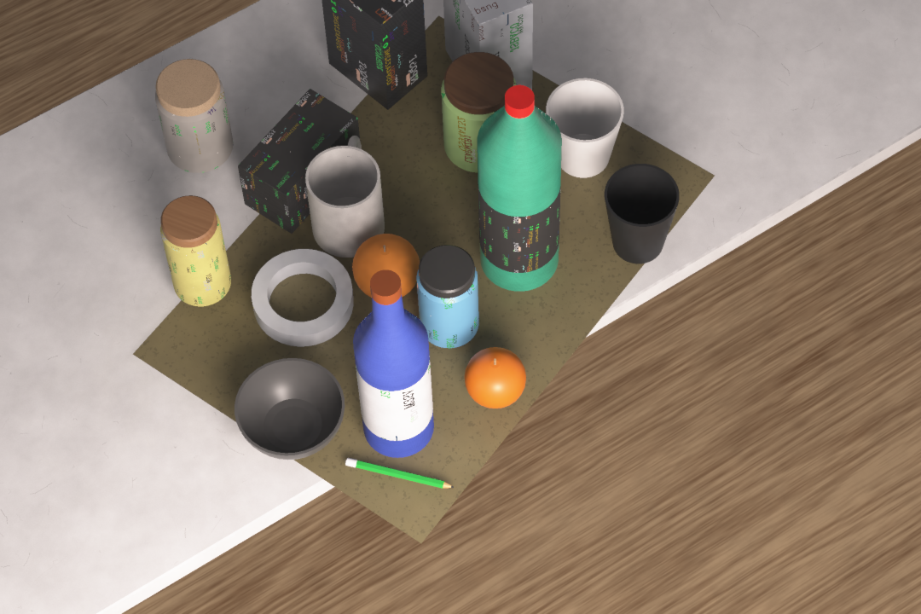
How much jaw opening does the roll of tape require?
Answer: 11 cm.
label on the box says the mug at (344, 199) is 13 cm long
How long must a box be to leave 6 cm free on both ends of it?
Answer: 25 cm.
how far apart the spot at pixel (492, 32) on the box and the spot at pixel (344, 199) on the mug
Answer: 26 cm.
